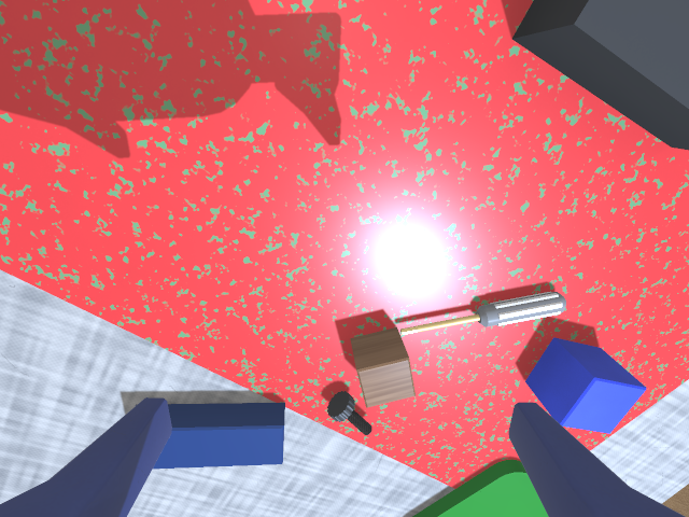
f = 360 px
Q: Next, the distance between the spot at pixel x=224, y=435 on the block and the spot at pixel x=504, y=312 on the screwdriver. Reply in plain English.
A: As the crow flies, the spot at pixel x=224, y=435 on the block to the spot at pixel x=504, y=312 on the screwdriver is 0.192 meters.
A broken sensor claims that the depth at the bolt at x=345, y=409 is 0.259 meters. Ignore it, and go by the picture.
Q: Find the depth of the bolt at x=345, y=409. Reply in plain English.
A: The depth of the bolt at x=345, y=409 is 0.237 meters.
